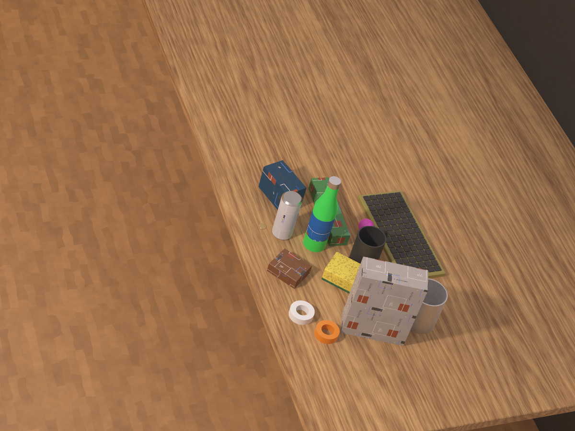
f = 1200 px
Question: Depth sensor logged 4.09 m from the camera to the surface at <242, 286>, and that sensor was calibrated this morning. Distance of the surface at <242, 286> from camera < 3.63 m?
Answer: nope

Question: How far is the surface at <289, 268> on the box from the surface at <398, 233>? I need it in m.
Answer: 0.35

